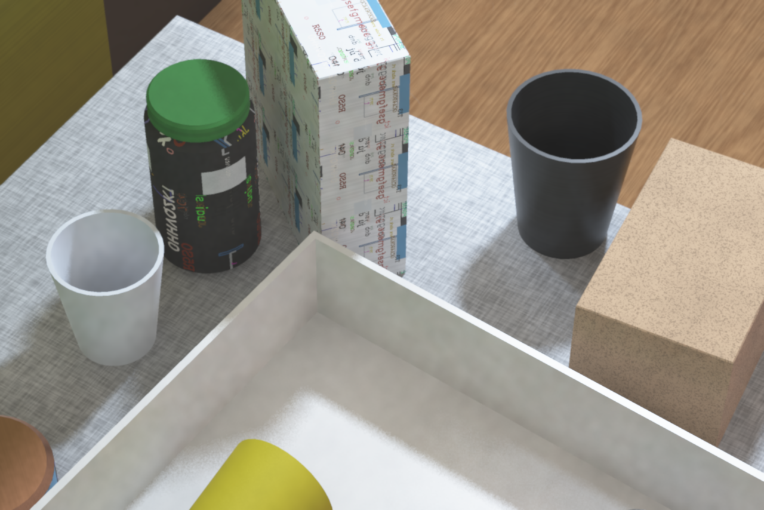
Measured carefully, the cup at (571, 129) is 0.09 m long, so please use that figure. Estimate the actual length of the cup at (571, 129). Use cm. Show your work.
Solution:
Physical span ≈ 9.0 cm (your figure)
There's nothing to calculate: the length is 9.0 cm.
